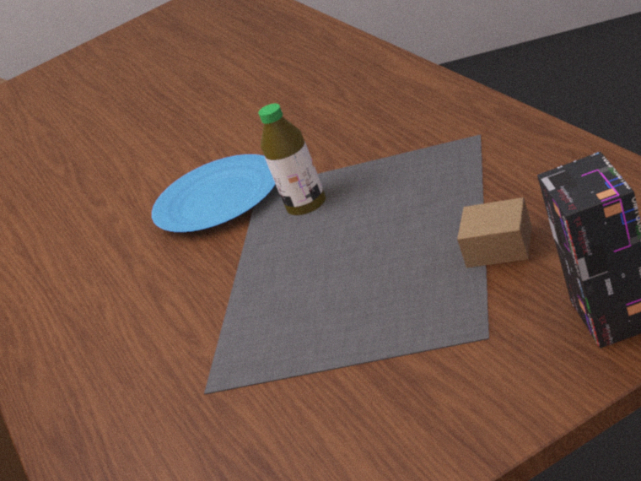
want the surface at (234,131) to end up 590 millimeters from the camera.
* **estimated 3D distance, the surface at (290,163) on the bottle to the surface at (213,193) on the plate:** 213 millimeters
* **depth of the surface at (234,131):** 1891 millimeters
